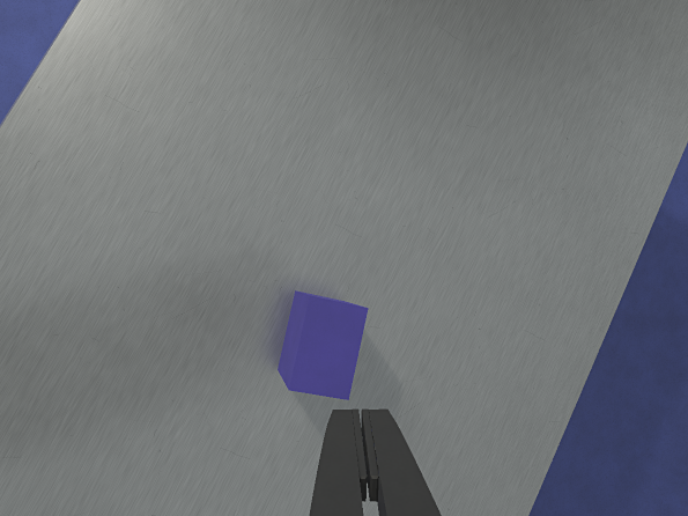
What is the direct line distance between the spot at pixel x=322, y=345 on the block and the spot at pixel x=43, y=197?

215 mm.

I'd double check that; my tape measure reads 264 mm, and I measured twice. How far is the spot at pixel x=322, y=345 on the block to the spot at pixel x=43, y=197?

264 mm.

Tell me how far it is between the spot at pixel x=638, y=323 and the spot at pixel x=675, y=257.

244 mm.

